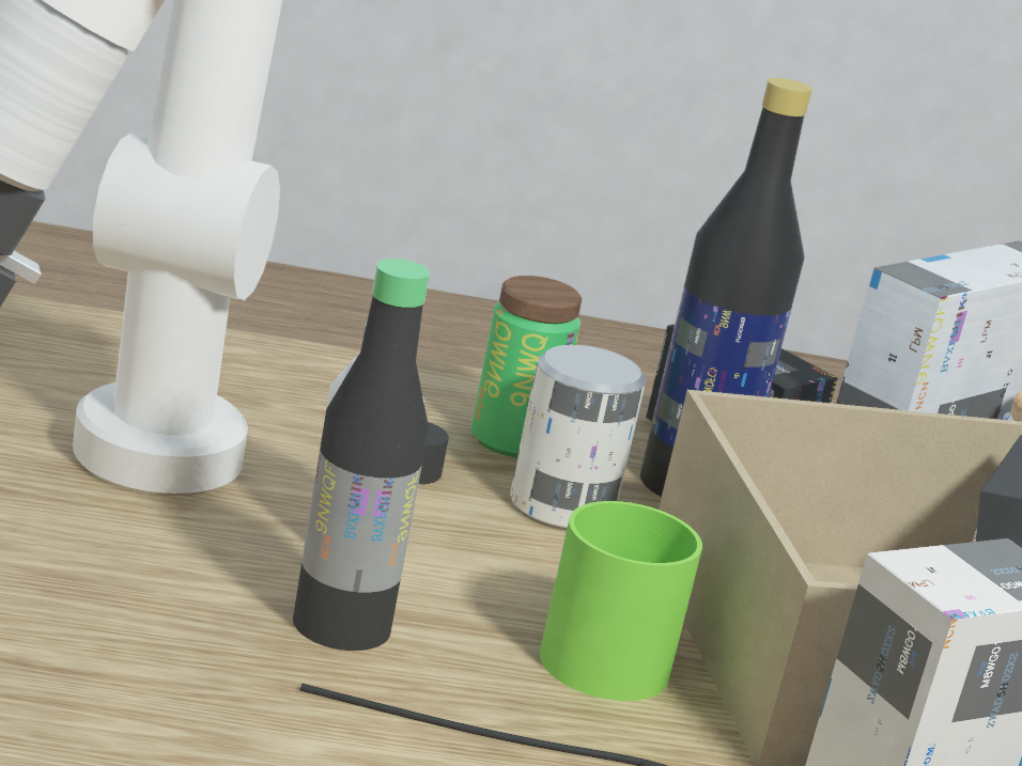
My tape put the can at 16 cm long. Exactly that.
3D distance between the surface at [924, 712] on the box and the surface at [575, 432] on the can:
49.2 cm
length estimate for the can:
16 cm
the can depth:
178.3 cm
